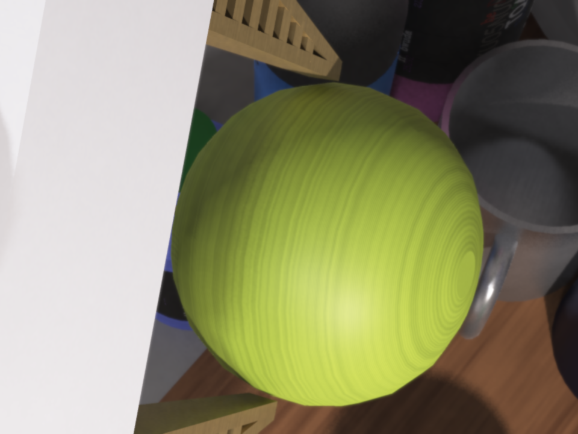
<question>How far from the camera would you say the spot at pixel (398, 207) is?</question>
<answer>about 9.9 in</answer>
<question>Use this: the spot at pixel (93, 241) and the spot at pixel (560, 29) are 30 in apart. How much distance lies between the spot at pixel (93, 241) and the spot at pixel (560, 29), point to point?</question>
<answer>30 in</answer>
